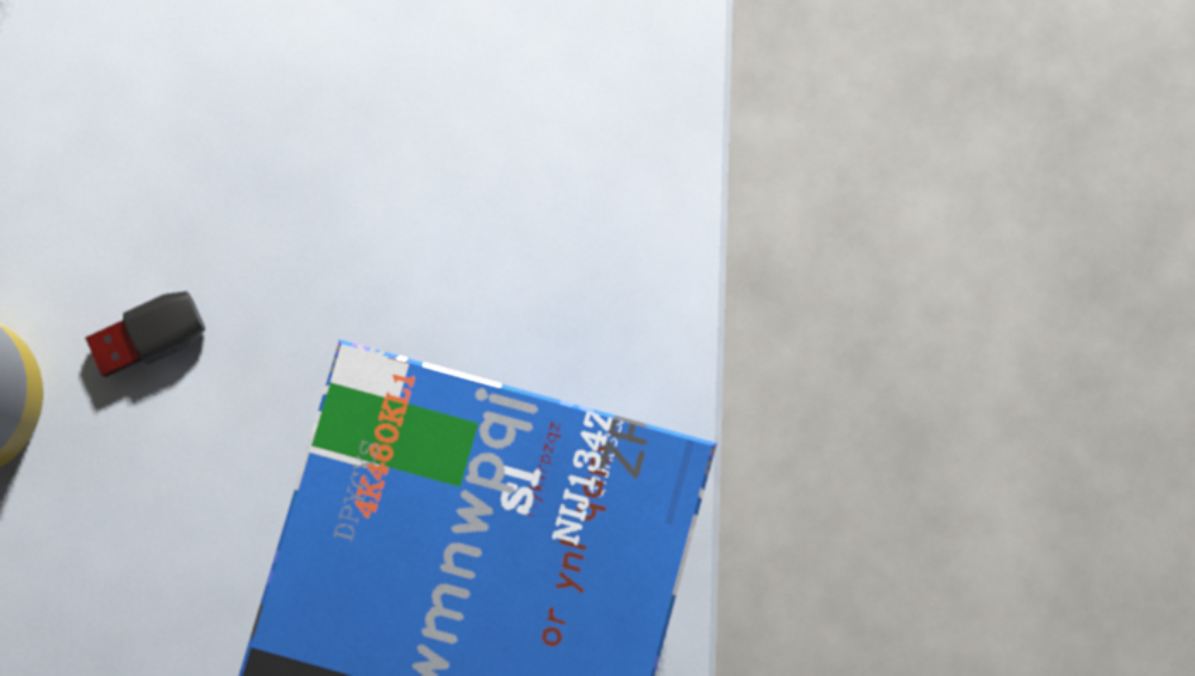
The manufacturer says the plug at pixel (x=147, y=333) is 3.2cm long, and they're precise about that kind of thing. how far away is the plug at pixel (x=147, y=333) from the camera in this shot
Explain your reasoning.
True size: about 3.2 cm (your figure)
Opposite edges: (93, 358), (196, 310)
Size in pixels = sqrt((196 - 93)^2 + (358 - 310)^2) = 114 px
Focal length: about 1800 px
Depth = focal length * true size / size in pixels = 1800 * 3.2 / 114 = 50.5 cm
